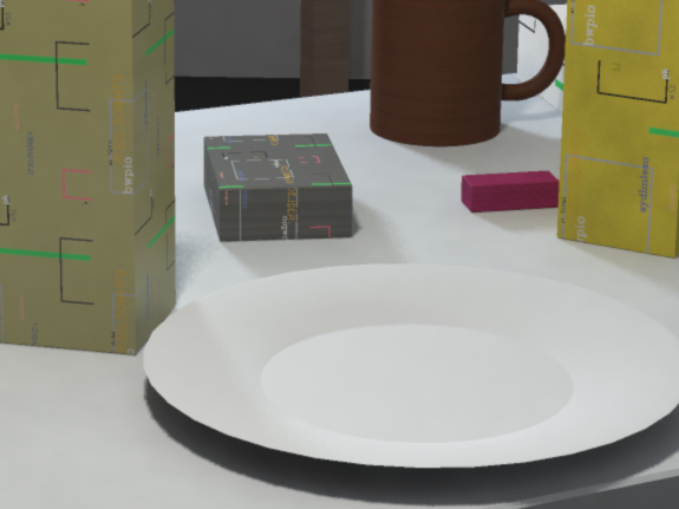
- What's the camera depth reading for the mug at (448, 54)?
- 1308 mm
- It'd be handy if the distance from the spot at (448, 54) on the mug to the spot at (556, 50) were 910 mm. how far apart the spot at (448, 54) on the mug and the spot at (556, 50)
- 75 mm
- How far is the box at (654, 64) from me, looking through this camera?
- 1128 mm
